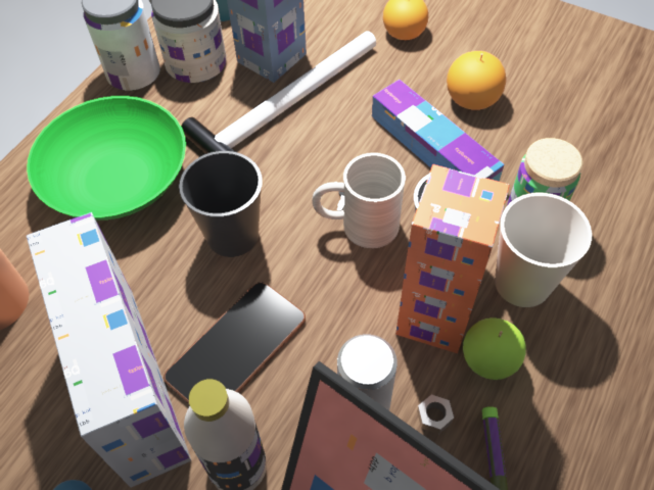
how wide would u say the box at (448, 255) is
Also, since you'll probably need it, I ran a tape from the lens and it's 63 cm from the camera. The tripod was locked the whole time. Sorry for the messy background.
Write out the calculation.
Distance ≈ 63.0 cm (your figure)
Edges: (408, 248), (485, 269)
Size in pixels = √((485 - 408)² + (269 - 248)²) = 80 px
Focal length ≈ 710 px
Real size = distance · size in pixels / focal length = 63.0 · 80 / 710 = 7.1 cm
